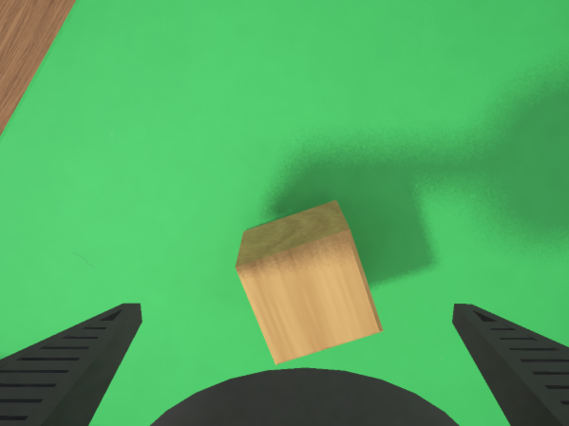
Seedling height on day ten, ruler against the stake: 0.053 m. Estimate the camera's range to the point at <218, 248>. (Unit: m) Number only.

0.185

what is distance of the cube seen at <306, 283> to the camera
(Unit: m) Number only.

0.147

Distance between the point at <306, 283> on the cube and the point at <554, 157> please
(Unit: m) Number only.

0.11

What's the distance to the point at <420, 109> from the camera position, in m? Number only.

0.17

